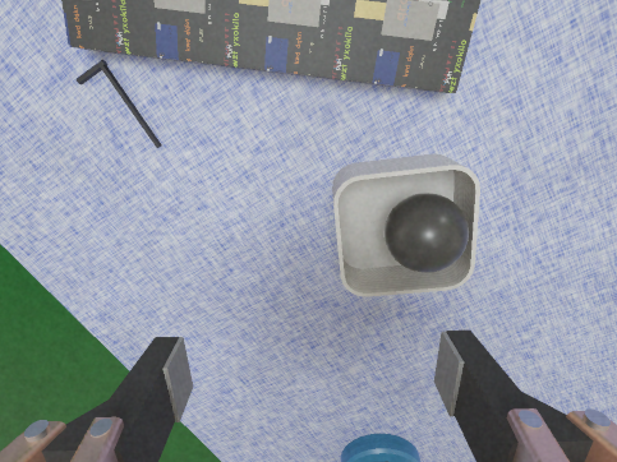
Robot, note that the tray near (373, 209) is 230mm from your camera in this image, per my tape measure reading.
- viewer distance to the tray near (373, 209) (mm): 230
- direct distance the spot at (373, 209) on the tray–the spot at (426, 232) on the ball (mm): 52
